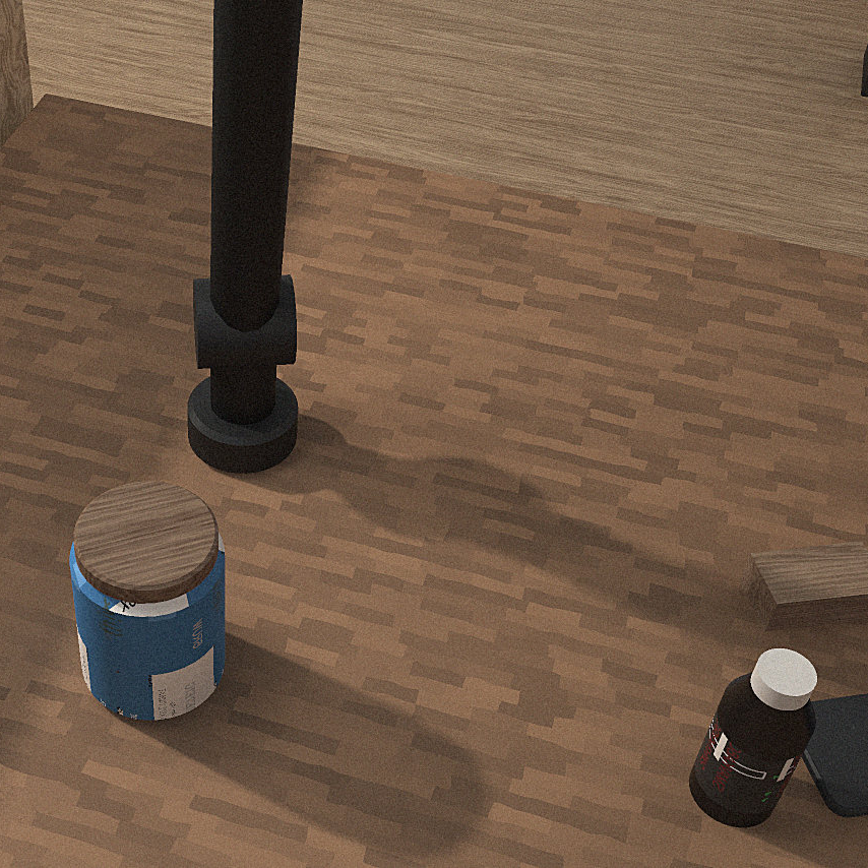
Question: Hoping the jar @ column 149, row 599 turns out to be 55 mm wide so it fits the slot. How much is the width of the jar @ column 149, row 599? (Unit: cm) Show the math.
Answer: Depth ~ 79.8 cm
Edge pixels: (74, 600), (224, 600)
Apparent size = 224 - 74 = 150 px
Focal length ~ 1440 px
Real size = depth * apparent size / focal length = 79.8 * 150 / 1440 = 8.3 cm
